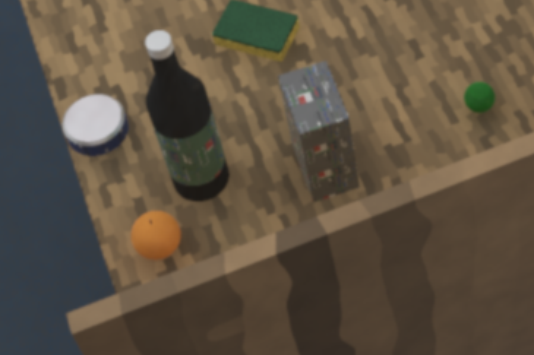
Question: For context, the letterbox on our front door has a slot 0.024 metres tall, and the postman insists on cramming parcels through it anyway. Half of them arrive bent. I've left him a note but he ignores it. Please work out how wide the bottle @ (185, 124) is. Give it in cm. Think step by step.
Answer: Depth: about 174.0 cm
Endpoints: (152, 124), (210, 107)
Apparent size = sqrt((210 - 152)^2 + (124 - 107)^2) = 60 px
Focal length: about 1410 px
Physical size = depth * apparent size / focal length = 174.0 * 60 / 1410 = 7.4 cm
